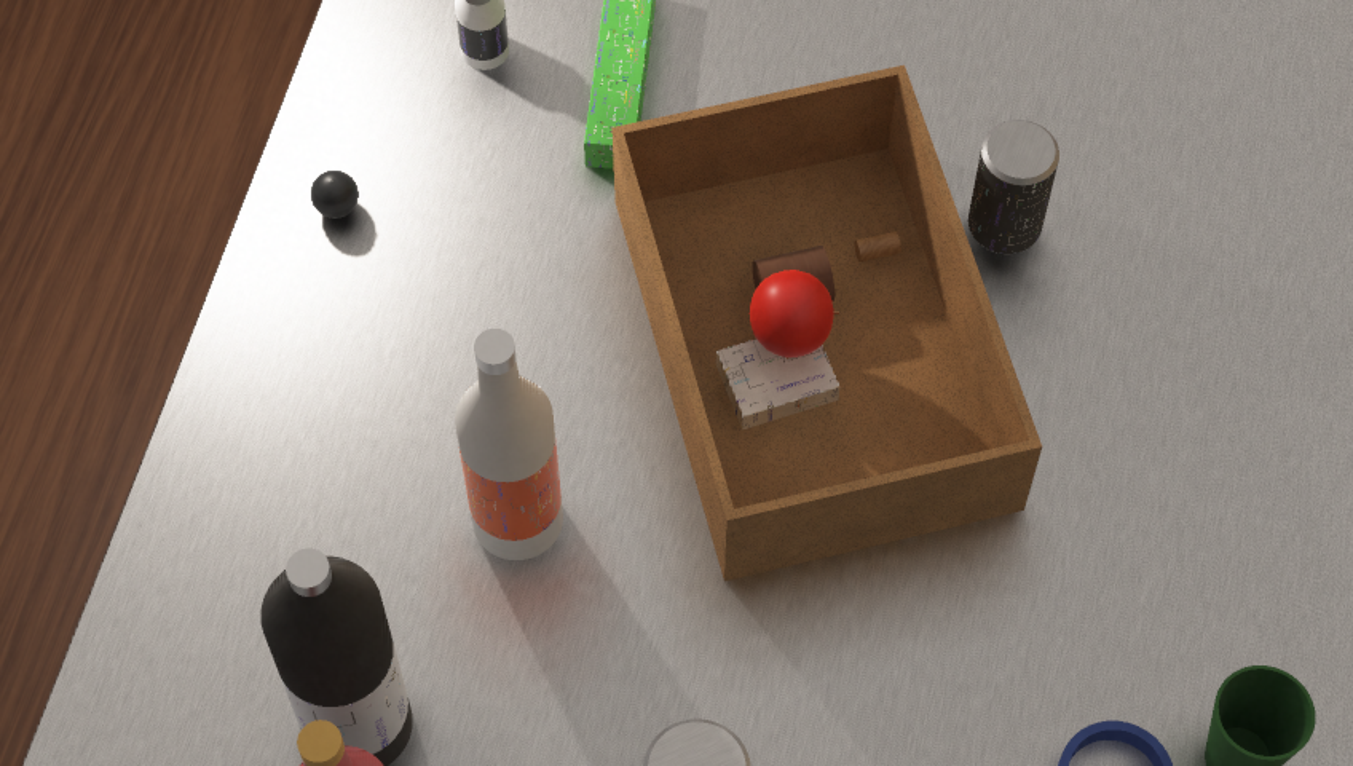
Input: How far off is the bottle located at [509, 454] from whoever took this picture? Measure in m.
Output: Approximately 1.92 m
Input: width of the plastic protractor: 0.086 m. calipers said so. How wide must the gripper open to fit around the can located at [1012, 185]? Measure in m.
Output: Approximately 0.06 m
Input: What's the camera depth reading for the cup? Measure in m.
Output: Approximately 2 m
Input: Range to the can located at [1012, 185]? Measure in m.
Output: Approximately 2.13 m
